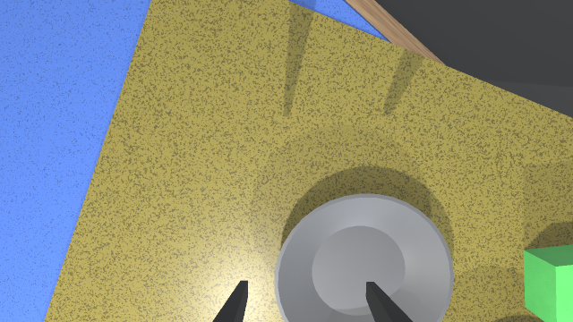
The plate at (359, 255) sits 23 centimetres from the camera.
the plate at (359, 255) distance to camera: 23 centimetres
